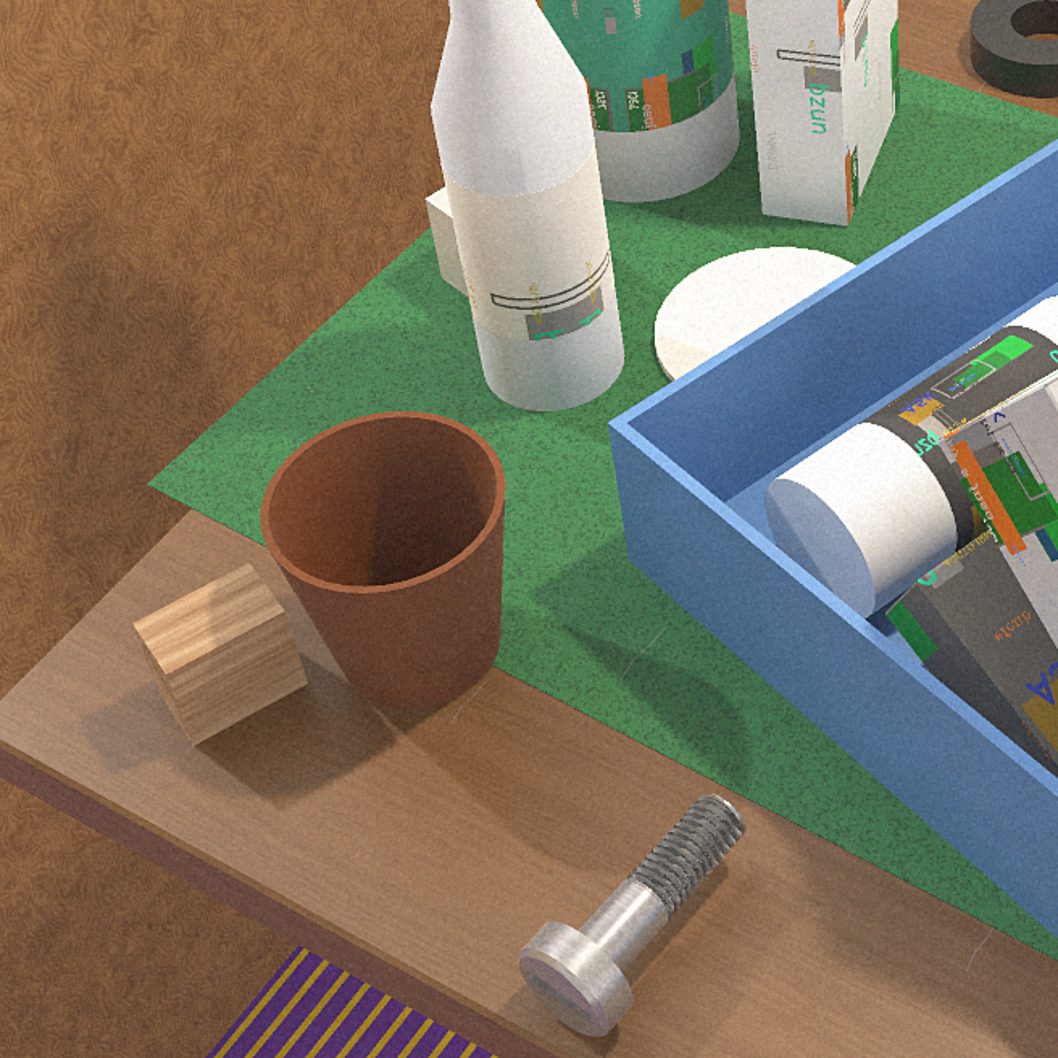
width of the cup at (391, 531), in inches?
3.3
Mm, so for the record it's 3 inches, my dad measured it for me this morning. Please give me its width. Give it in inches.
3
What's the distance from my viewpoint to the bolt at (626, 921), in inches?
26.7
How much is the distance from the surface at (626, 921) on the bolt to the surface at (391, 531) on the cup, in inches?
7.1
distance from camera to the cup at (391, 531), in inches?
31.4
